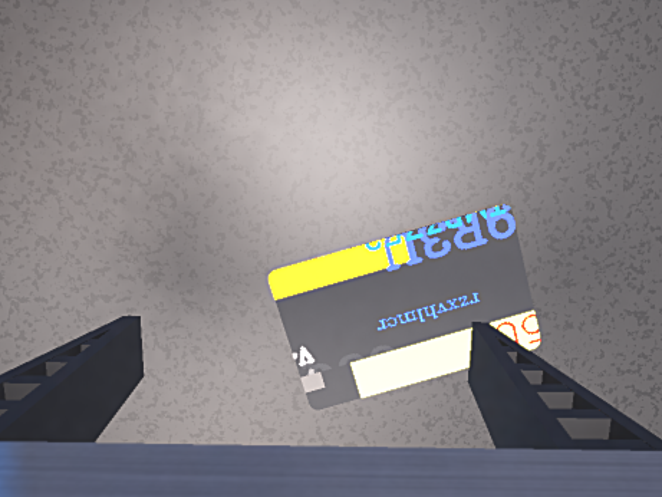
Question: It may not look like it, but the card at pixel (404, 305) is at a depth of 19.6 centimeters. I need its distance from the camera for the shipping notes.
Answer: It's 19.6 centimeters, as stated.

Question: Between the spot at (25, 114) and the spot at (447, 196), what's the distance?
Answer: 13.7 centimeters

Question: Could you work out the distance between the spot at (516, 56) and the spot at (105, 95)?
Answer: Straight line: 13.1 centimeters.

